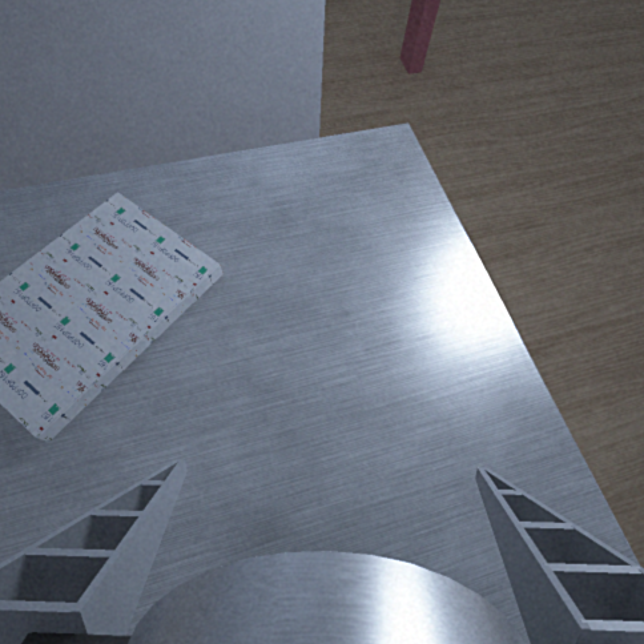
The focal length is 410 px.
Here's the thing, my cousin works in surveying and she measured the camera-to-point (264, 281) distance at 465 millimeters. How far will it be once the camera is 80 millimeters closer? 385 millimeters.
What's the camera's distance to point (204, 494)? 363 millimeters.
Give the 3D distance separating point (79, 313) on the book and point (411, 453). 360 millimeters.
